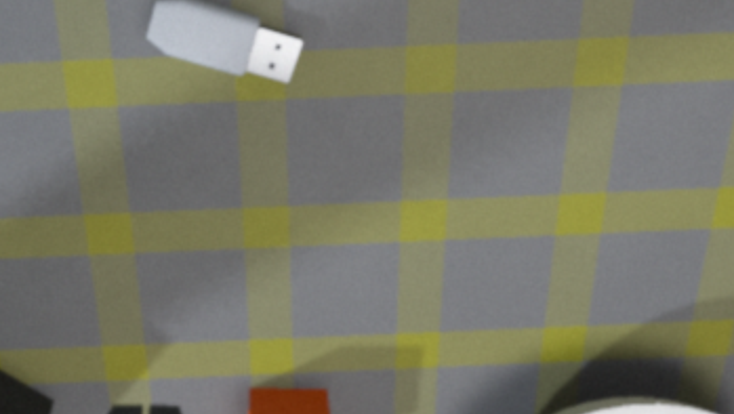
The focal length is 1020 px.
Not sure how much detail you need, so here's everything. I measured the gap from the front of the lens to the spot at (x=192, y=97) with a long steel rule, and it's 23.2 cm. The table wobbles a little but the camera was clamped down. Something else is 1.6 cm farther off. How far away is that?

24.8 cm

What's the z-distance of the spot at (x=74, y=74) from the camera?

22.6 cm

